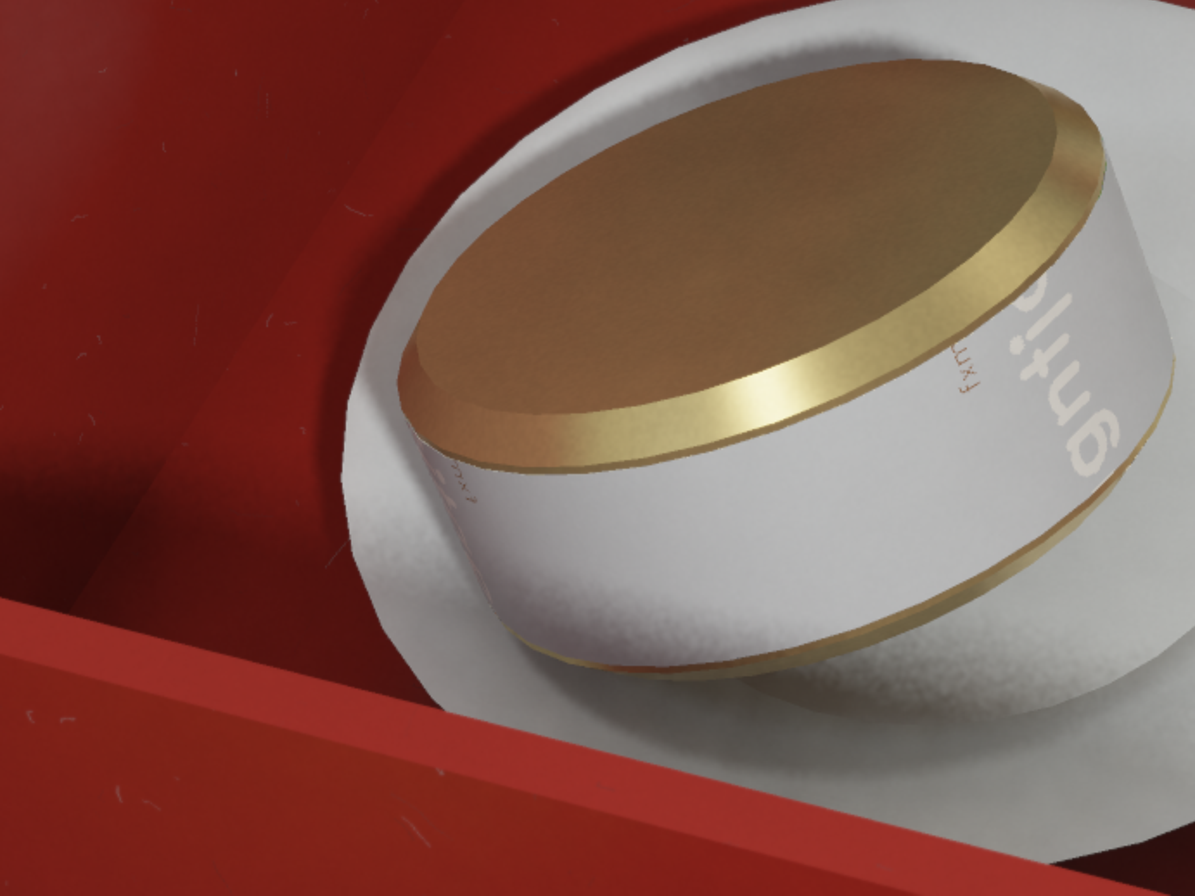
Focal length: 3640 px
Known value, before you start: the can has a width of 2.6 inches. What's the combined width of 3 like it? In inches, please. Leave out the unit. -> 7.8
